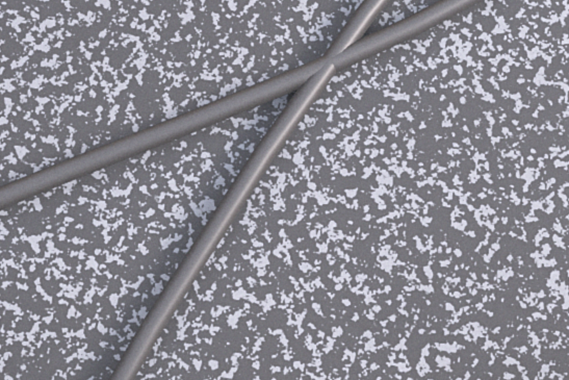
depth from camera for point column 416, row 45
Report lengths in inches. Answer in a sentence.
That's 9.8 in.
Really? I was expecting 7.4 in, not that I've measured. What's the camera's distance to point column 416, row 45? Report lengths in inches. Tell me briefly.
9.8 in from the camera.
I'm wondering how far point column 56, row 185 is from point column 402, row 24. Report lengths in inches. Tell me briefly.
Roughly 3.1 in.
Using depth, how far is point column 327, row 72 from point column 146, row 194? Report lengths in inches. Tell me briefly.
Roughly 1.8 in.
